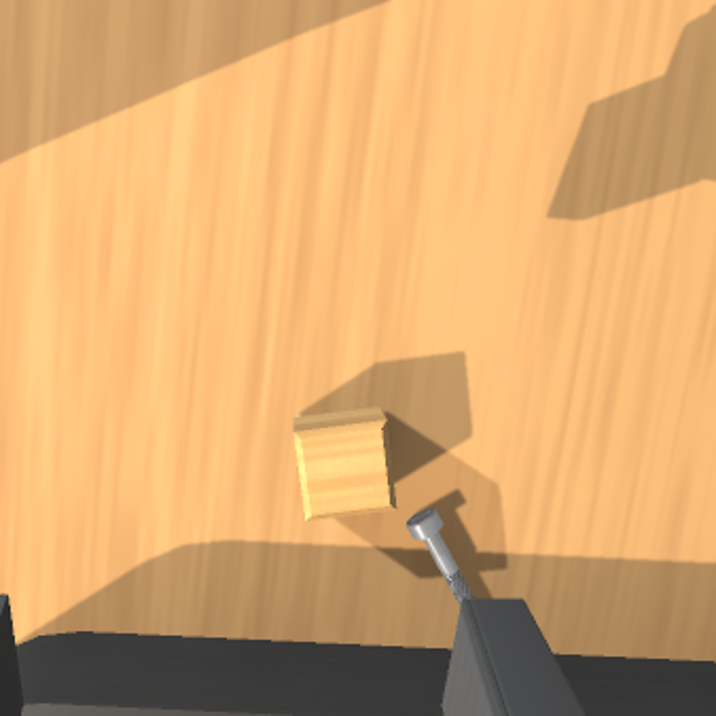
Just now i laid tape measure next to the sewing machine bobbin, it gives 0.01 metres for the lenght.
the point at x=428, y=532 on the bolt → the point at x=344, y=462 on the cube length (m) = 0.029
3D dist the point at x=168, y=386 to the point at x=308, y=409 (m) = 0.032
